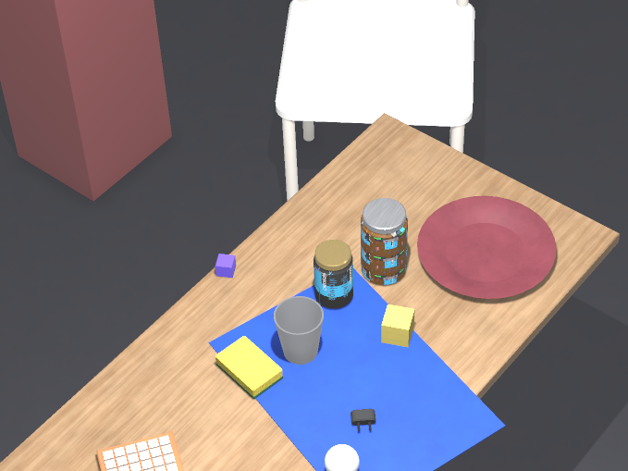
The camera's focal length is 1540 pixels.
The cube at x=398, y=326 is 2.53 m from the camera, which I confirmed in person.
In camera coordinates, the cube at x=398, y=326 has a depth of 2.53 m.
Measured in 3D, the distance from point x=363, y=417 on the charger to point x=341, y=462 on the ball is 0.12 m.
